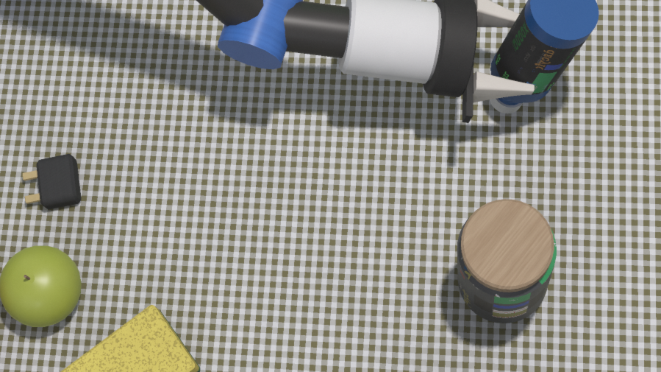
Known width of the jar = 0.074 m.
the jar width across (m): 0.074
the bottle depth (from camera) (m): 1.035
